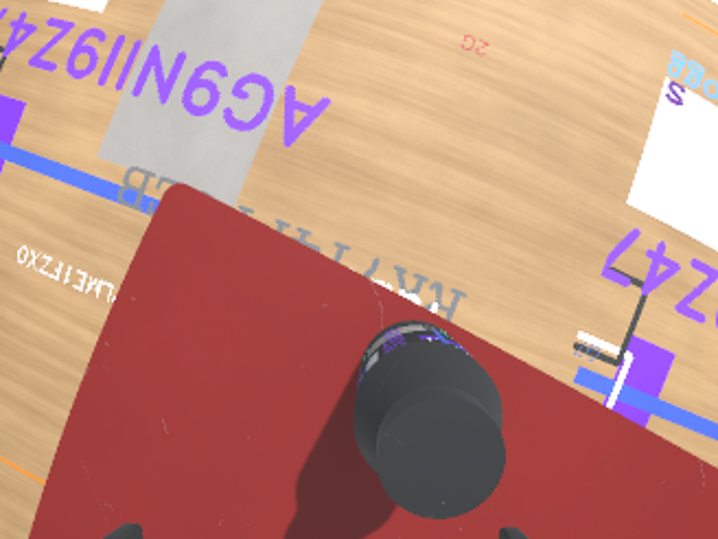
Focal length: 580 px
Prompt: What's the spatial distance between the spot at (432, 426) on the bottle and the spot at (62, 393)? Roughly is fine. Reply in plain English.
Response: About 20cm apart.

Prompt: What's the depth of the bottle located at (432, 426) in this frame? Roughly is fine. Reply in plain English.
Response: That's 13cm.

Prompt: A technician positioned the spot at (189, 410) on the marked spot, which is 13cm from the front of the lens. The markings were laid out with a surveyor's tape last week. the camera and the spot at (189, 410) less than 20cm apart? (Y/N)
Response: Y

